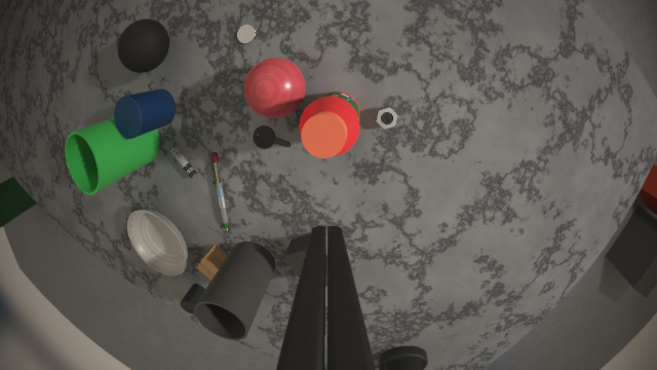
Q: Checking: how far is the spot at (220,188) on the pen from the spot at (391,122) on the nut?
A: Roughly 21 centimetres
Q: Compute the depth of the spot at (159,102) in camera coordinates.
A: Roughly 25.6 centimetres
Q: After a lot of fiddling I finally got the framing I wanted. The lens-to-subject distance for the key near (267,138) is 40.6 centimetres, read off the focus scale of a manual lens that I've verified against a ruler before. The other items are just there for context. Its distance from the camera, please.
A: 40.6 centimetres
